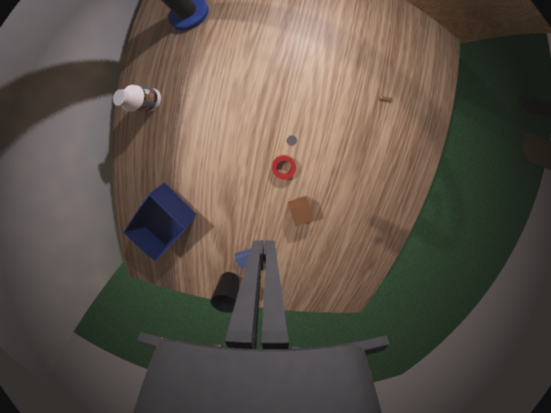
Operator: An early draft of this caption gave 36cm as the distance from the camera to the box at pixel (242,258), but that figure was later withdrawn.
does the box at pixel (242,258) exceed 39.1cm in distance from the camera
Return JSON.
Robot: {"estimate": true}
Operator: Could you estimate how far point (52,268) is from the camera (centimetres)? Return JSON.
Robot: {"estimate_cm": 25.9}
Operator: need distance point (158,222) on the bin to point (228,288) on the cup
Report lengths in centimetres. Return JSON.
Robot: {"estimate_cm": 25}
